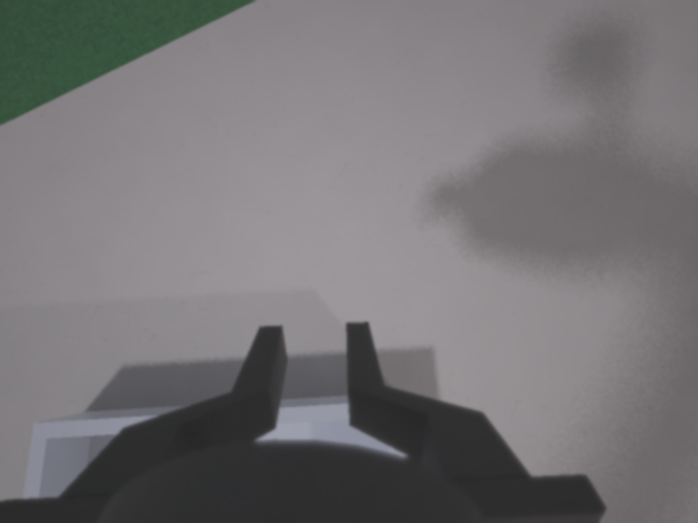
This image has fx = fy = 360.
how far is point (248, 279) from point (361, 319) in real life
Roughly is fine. ~8 centimetres
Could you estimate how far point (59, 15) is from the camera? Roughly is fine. ~117 centimetres
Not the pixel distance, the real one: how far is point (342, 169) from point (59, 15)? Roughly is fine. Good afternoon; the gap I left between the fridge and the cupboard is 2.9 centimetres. ~151 centimetres
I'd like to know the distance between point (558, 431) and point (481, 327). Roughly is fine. ~7 centimetres
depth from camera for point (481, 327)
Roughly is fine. ~24 centimetres
